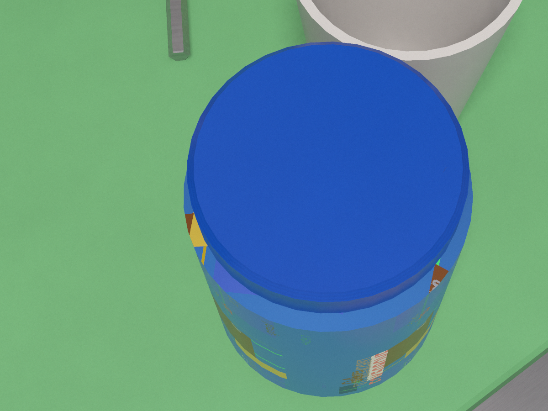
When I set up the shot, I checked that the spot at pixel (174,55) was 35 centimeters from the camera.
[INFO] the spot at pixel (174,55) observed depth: 35 centimeters
